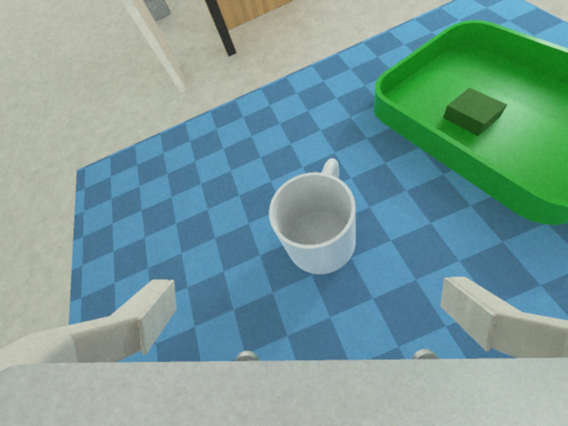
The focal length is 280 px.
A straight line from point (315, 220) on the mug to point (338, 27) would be 158.5 centimetres long.
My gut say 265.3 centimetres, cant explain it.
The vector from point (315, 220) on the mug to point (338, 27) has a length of 158.5 centimetres.
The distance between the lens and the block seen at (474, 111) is 32.7 centimetres.
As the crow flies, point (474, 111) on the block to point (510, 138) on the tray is 5 centimetres.
